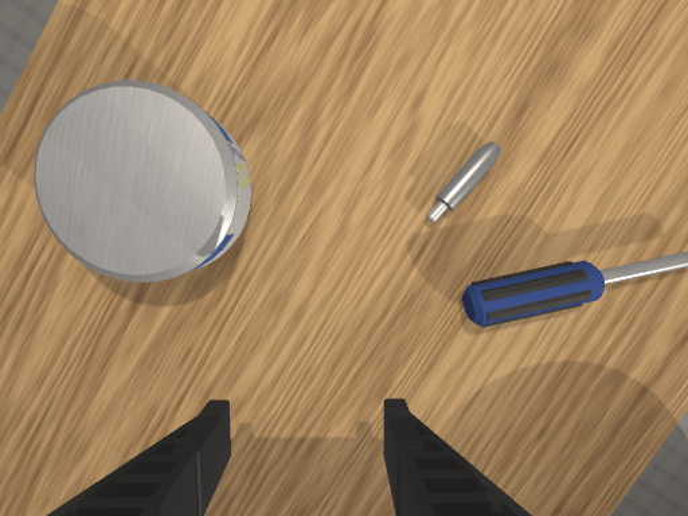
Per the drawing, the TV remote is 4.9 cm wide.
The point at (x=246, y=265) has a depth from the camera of 19 cm.
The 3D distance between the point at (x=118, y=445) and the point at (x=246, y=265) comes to 12 cm.
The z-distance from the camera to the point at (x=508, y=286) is 17 cm.
